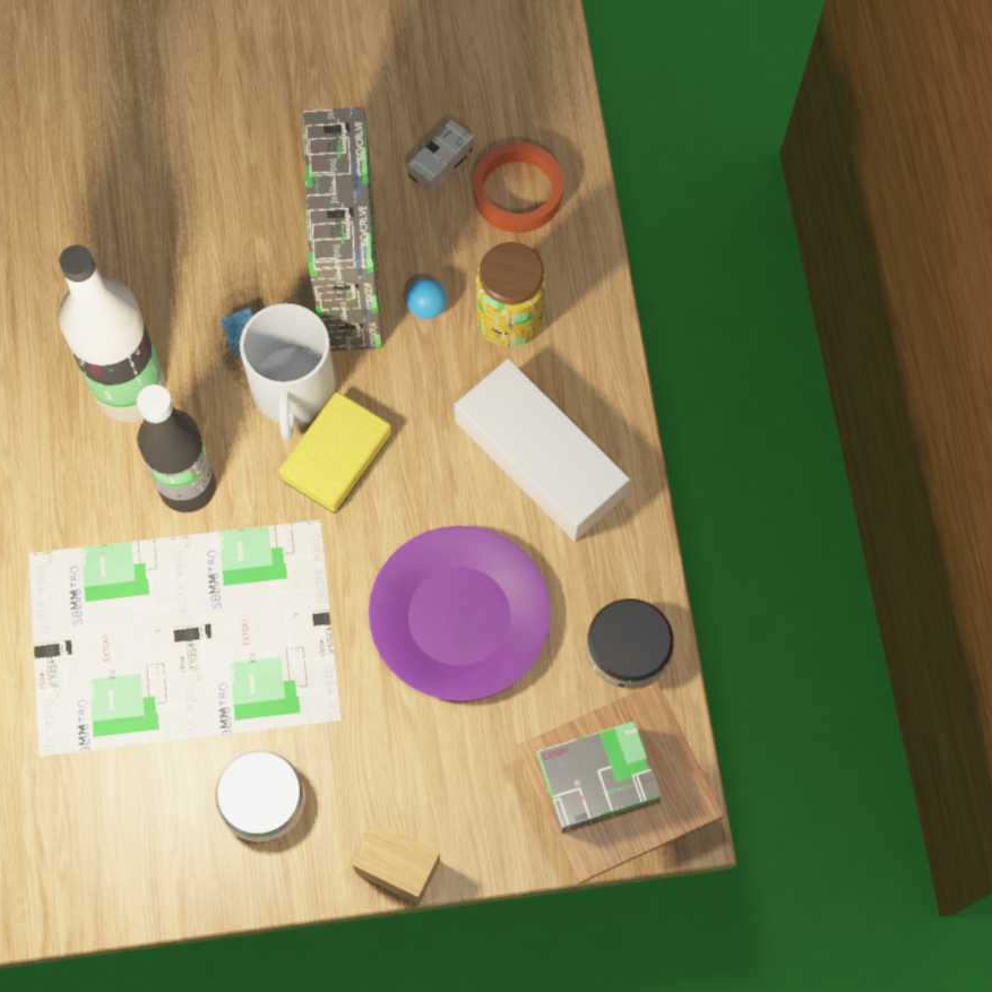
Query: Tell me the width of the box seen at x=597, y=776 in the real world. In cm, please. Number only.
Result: 10
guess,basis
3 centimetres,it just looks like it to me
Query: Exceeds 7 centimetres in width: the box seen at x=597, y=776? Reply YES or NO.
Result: YES
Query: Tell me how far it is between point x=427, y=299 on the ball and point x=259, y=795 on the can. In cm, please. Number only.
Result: 54
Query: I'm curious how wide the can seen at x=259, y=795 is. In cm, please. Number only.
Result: 9
